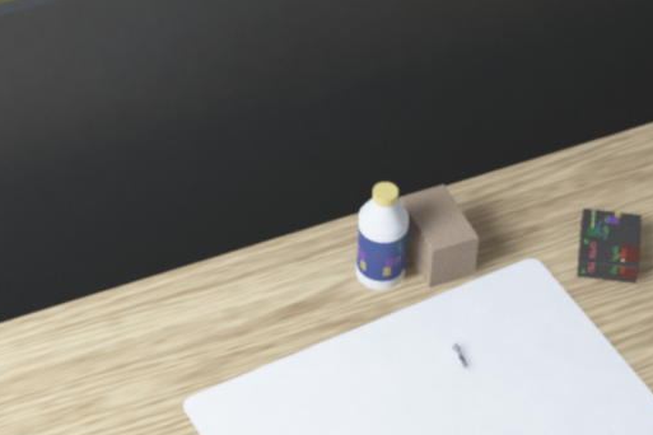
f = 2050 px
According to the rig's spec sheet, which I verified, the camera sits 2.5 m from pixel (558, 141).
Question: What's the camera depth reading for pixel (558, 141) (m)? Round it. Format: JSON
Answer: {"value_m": 2.5}

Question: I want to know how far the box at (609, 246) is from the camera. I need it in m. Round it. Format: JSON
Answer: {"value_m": 2.1}

